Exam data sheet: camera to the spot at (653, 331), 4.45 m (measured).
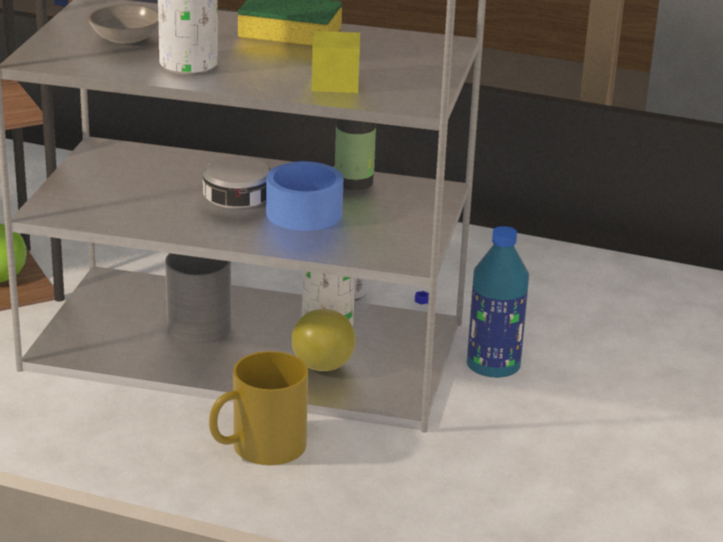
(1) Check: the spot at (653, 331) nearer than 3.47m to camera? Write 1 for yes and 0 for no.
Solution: 0
